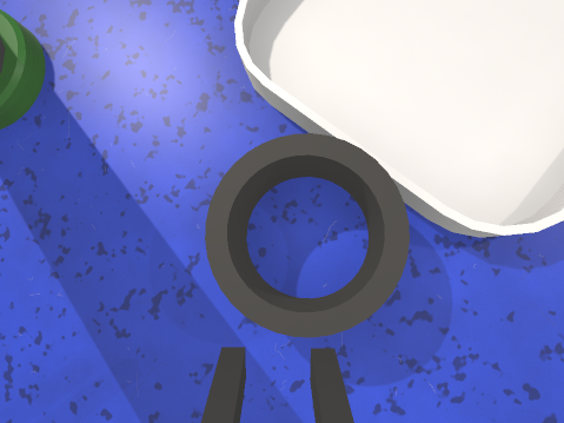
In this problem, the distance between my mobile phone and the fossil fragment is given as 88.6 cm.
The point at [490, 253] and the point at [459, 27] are 14.3 cm apart.
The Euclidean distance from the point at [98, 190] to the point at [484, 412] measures 27.3 cm.
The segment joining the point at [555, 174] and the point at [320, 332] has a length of 16.6 cm.
